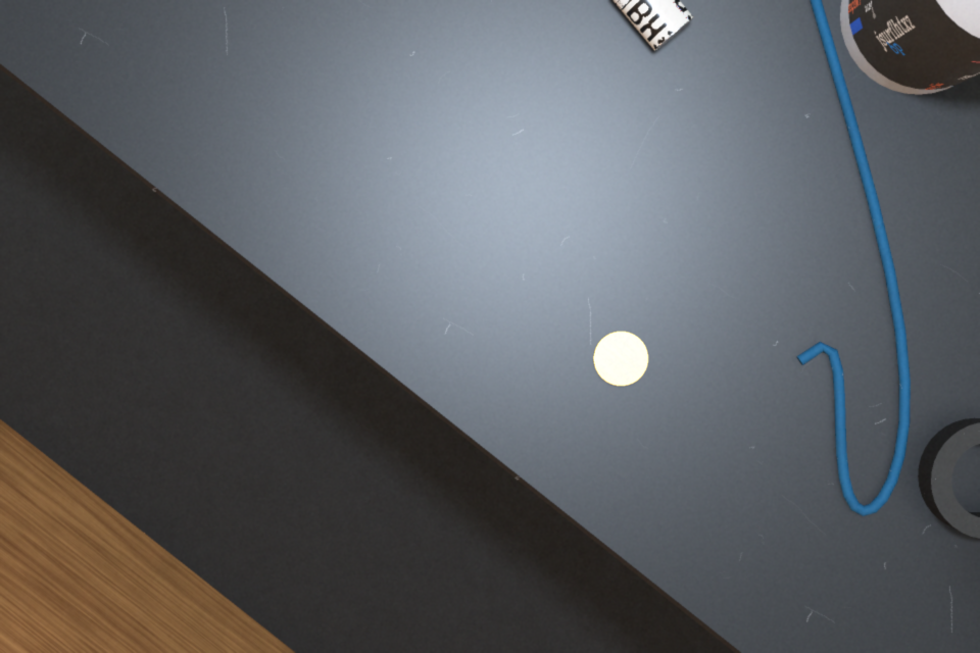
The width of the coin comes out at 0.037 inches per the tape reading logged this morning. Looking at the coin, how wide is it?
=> It looks closer to 0.9 inches, so I'd double-check that 0.037 inches.
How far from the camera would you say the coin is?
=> About 25.2 inches
